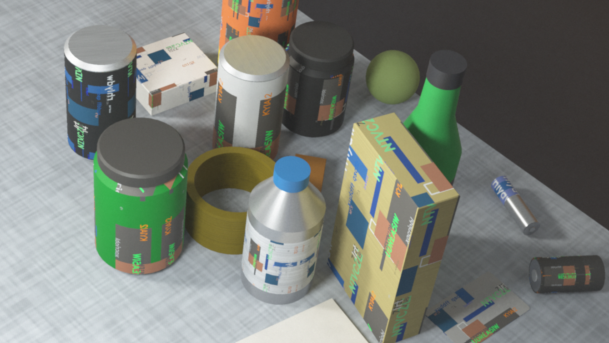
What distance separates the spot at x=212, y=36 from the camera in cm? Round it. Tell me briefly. Approximately 130 centimetres.
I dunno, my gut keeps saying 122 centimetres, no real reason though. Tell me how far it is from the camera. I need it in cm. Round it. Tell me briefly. Roughly 130 centimetres.
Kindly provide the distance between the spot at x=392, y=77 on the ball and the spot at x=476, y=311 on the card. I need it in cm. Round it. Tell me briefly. Just about 27 centimetres.
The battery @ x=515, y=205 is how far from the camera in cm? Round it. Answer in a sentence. It's roughly 114 centimetres from the lens.
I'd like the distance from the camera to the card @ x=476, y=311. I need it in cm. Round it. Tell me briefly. Depth: 107 centimetres.
